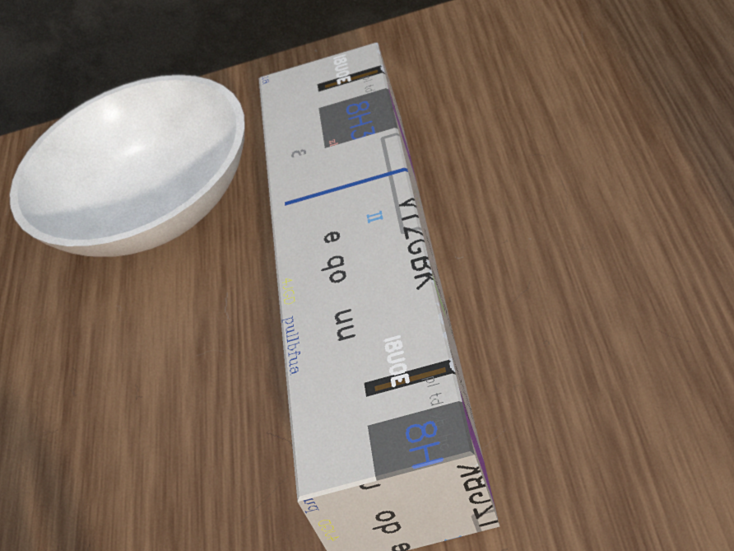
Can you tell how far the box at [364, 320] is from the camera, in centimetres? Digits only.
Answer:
29.7
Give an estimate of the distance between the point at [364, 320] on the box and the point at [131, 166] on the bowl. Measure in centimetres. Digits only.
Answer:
17.1
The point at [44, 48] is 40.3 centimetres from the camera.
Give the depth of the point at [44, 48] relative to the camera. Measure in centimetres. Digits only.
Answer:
40.3
